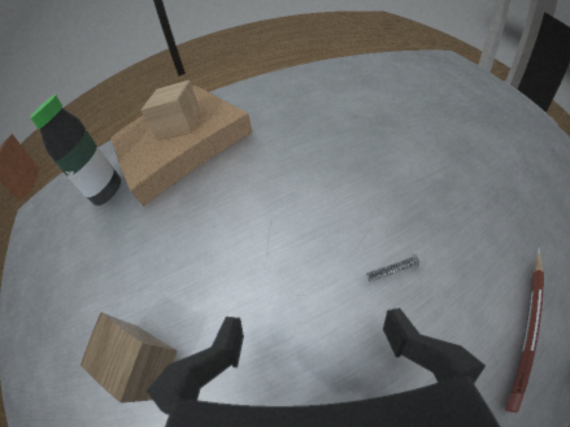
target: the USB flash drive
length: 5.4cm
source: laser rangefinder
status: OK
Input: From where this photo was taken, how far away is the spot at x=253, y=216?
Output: I'd say 17.2cm.
